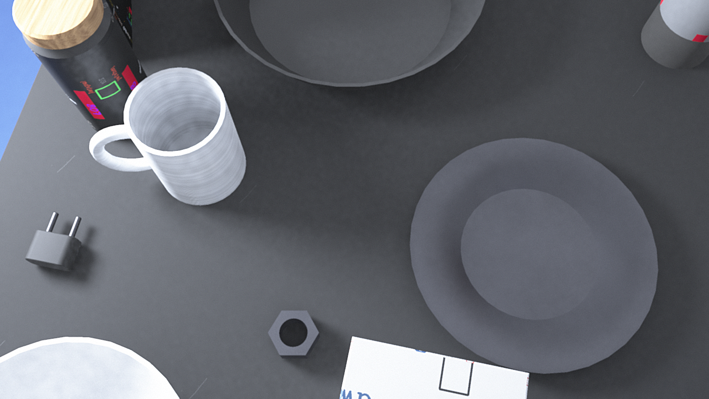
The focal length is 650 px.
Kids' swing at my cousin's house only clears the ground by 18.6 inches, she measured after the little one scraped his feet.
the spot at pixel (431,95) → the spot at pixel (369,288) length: 7.1 inches
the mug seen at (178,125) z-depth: 20.8 inches
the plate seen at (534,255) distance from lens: 19.8 inches
